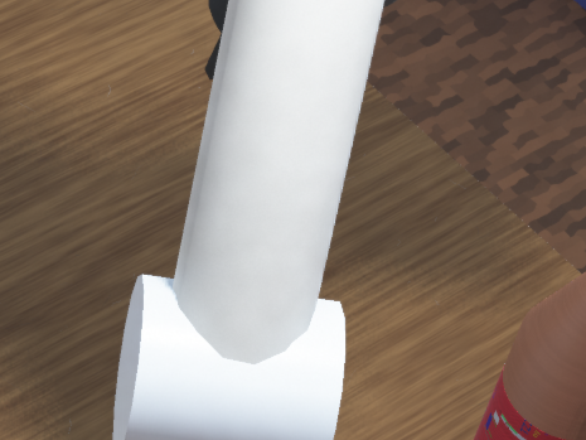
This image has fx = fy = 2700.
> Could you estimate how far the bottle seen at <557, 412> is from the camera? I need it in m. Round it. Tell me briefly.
I'd estimate 1.5 meters.
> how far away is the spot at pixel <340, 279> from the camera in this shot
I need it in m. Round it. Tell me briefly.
Somewhere near 1.7 meters.
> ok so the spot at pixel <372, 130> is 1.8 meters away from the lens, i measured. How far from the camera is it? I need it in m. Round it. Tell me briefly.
I'll go with the given 1.8 meters.
